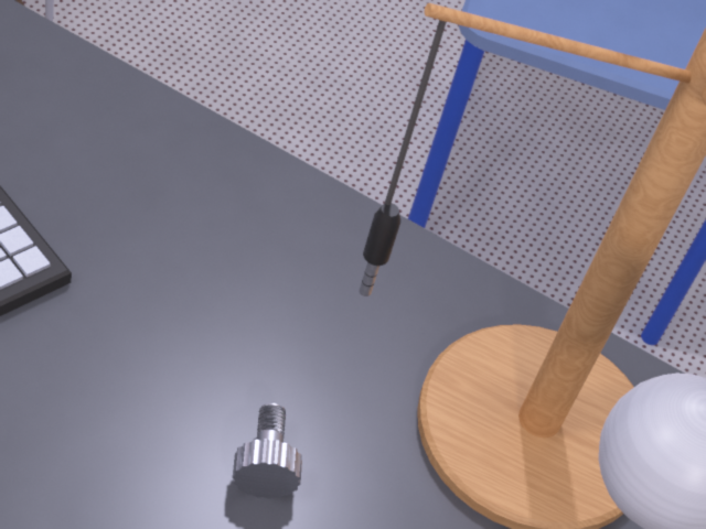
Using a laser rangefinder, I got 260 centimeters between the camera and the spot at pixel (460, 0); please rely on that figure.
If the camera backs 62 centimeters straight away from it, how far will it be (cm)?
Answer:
322
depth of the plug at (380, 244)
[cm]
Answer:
70.9
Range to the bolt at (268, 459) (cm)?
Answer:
81.5
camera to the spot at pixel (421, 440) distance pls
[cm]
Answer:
88.3
